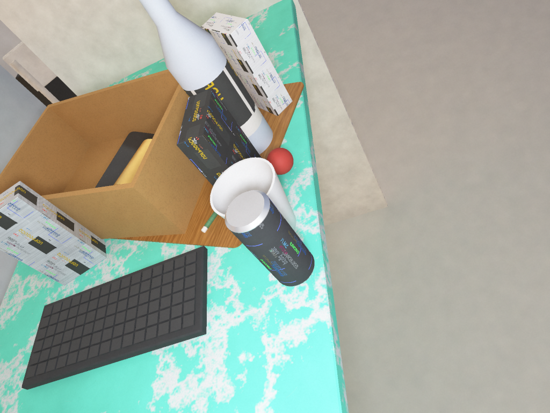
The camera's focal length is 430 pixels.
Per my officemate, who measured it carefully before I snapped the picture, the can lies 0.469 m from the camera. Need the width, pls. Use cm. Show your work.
Depth: about 46.9 cm (from the question)
Endpoints: (253, 255), (288, 222)
Size in the image = sqrt((288 - 253)^2 + (255 - 222)^2) = 48 px
Actual size = depth * size in the image / focal length = 46.9 * 48 / 430 = 5.2 cm
